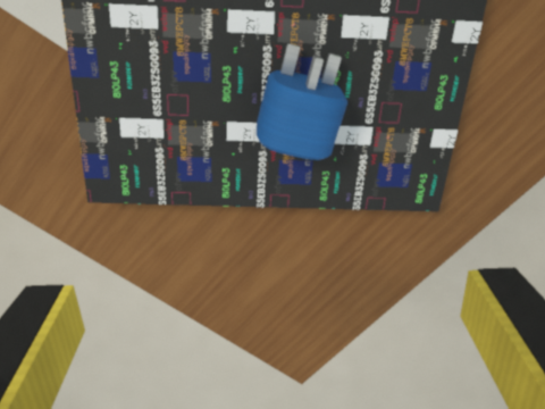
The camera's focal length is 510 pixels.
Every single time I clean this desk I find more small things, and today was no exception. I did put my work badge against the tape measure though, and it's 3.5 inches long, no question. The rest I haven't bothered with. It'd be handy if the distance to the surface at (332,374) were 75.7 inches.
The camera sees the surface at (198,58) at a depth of 10.7 inches.
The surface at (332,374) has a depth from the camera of 66.8 inches.
